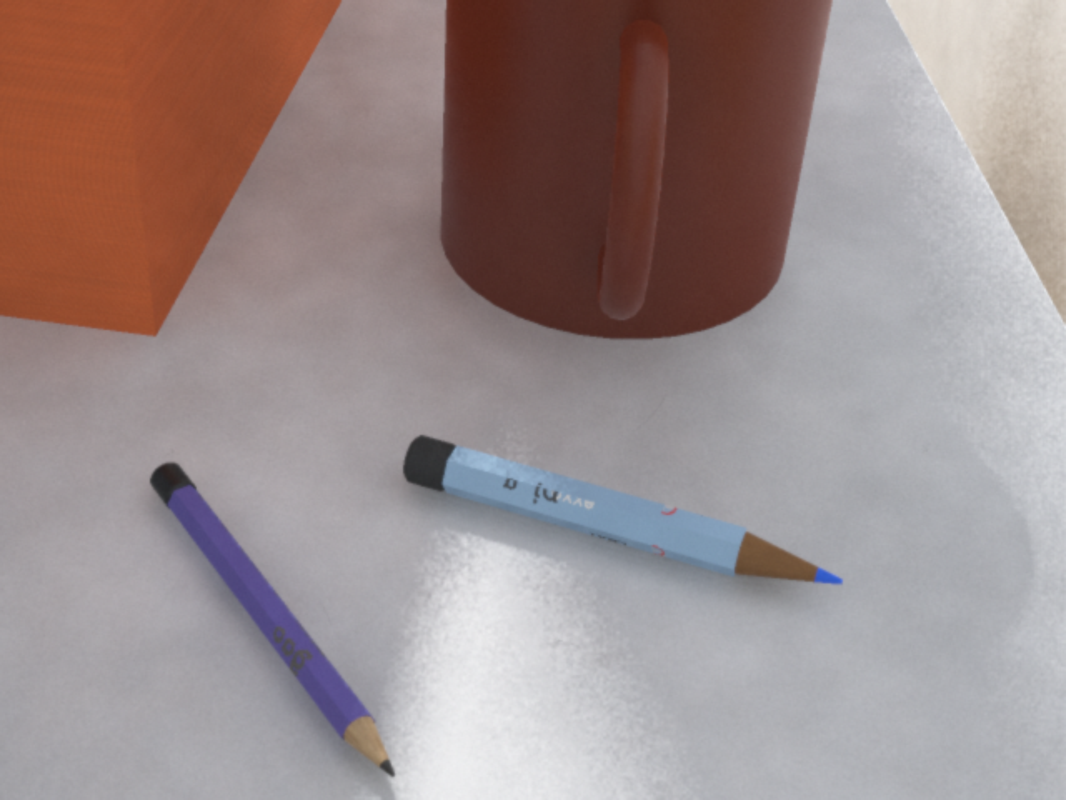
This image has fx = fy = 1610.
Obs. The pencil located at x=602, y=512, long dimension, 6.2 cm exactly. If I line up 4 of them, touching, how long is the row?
24.8 cm
